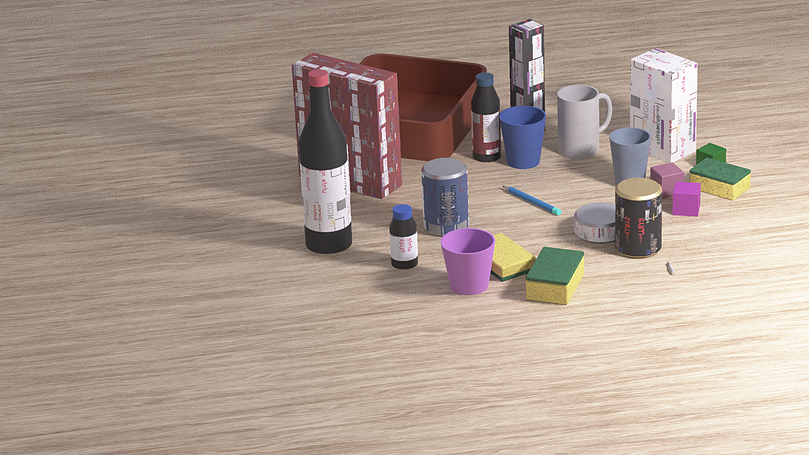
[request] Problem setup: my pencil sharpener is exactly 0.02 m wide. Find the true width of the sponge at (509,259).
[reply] About 0.06 m
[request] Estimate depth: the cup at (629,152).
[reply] About 3.84 m
